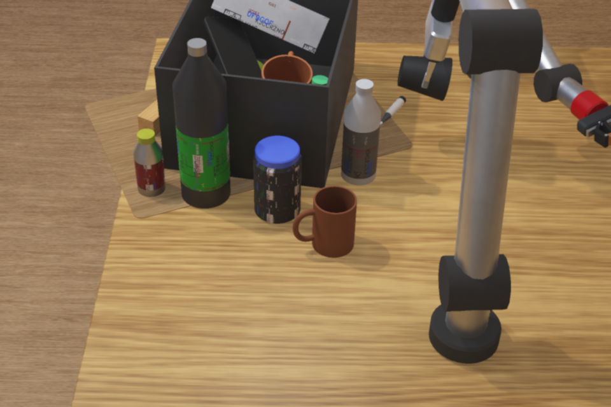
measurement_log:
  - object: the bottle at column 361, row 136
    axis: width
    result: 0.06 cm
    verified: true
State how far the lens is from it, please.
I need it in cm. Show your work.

0.06 cm can't be right, so I'll go by the picture.
Real span ≈ 6.2 cm
Edges: (343, 130), (379, 133)
Apparent span = √((379 − 343)² + (133 − 130)²) = 36 px
Focal length ≈ 990 px
Distance = focal length × real span ÷ apparent span = 990 × 6.2 ÷ 36 = 170.5 cm
